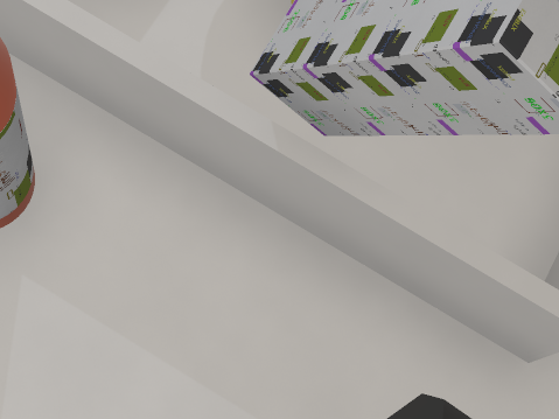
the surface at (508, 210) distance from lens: 22 inches
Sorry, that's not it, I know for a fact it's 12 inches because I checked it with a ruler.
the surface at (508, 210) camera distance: 12 inches
